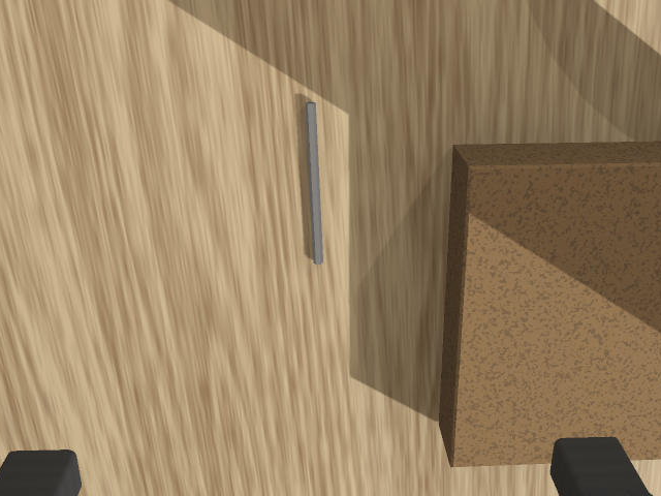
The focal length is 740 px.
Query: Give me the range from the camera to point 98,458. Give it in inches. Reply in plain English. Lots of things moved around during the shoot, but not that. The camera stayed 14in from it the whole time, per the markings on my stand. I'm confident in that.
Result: The camera is 14in from point 98,458.
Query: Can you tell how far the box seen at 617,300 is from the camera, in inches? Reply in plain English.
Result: 11.5in from the camera.
